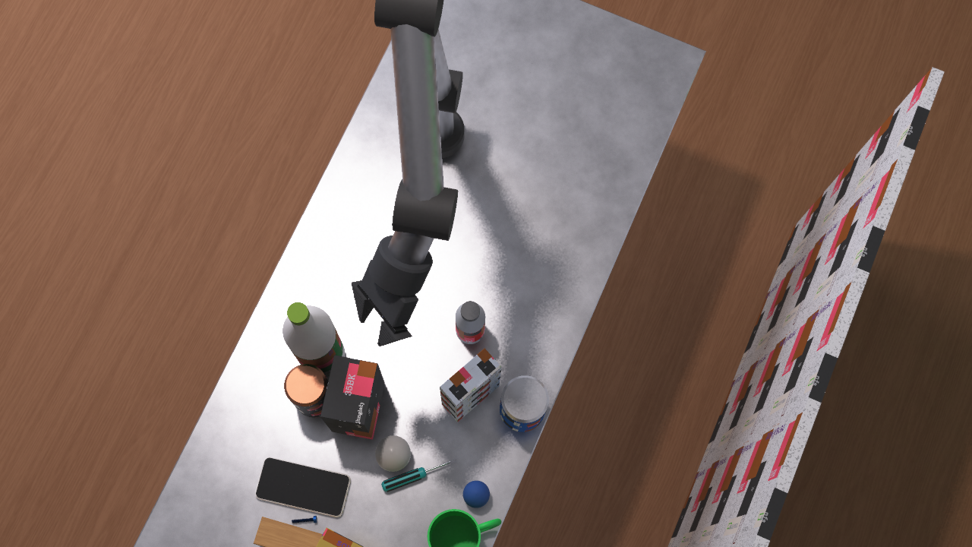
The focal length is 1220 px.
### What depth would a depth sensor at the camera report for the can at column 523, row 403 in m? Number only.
1.87

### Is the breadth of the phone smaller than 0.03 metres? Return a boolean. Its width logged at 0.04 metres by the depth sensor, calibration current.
False

